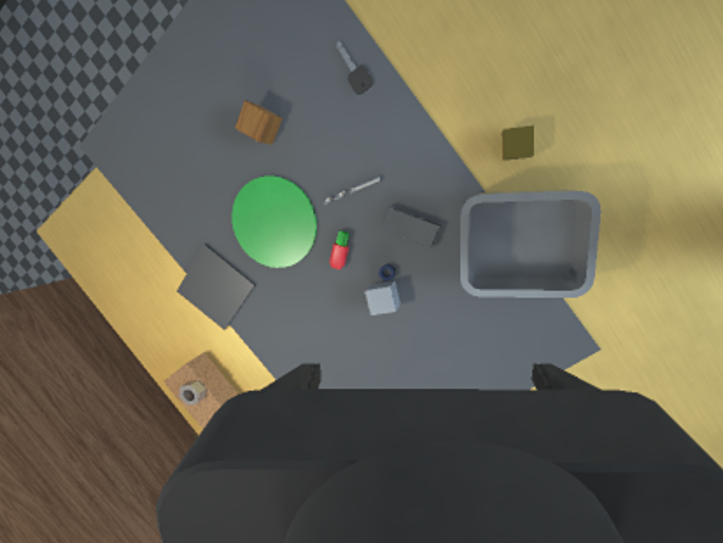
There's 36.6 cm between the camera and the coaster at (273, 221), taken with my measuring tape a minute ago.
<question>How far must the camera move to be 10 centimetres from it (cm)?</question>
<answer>Going by the figure you gave, it's 26.6 centimetres.</answer>
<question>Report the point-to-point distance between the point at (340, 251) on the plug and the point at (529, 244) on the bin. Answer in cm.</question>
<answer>15.6 centimetres</answer>
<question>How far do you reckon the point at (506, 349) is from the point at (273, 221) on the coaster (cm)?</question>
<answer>It comes to 23.4 centimetres.</answer>
